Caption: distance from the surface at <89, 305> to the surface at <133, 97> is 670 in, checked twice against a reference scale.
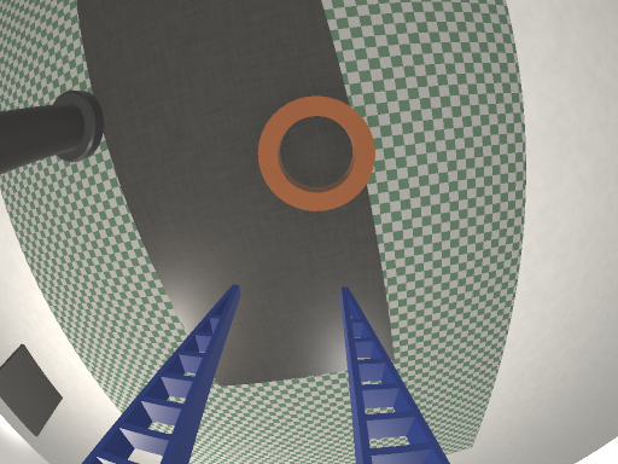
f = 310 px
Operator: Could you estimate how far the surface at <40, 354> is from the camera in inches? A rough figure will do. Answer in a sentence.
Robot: It's roughly 56 in from the lens.
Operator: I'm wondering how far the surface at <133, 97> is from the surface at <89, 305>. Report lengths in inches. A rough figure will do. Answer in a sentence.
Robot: 670 in can't be right. It looks like about 13 in.
